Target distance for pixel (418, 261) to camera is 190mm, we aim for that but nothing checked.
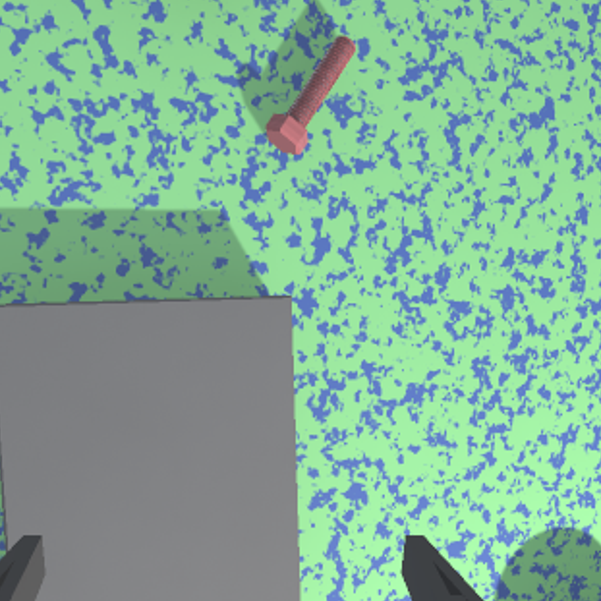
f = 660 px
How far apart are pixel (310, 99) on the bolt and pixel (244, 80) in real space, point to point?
The distance is about 23mm.

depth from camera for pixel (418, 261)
Pixel (418, 261) sits about 246mm away.

